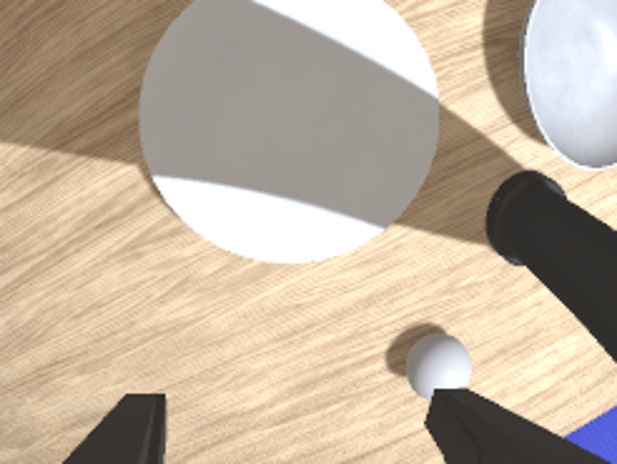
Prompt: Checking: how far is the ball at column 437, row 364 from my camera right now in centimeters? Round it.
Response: Looks like 41 cm.

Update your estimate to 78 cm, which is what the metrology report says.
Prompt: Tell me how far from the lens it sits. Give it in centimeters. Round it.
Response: 78 cm from the camera.

